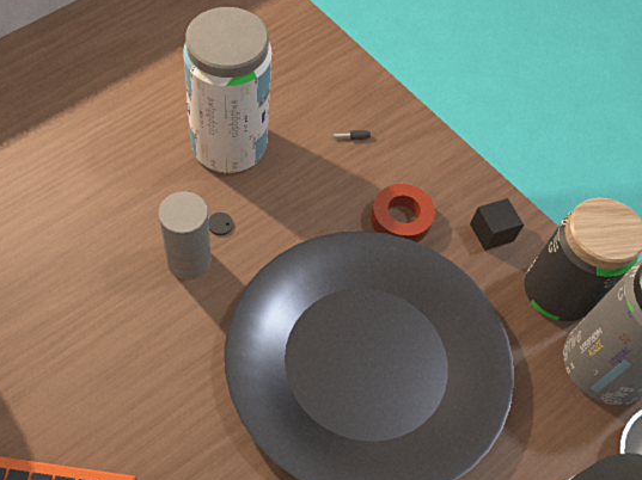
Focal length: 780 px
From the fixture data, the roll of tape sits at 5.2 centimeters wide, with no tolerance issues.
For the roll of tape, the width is 5.2 centimeters.
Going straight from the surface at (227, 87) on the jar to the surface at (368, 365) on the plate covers 24.4 centimeters.
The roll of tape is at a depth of 68.6 centimeters.
